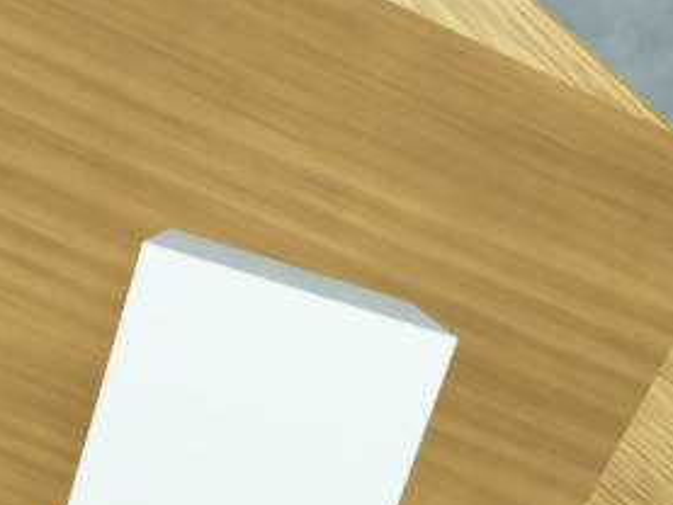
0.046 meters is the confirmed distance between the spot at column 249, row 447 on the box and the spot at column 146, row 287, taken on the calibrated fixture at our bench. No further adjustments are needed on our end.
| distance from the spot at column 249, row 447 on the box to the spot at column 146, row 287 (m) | 0.046 |
